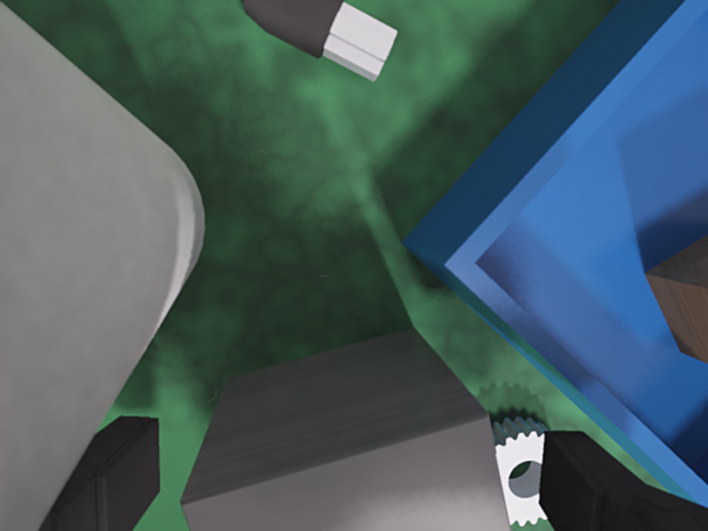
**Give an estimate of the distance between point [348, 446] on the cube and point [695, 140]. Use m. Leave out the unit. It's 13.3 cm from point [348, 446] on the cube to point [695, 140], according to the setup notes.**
0.133

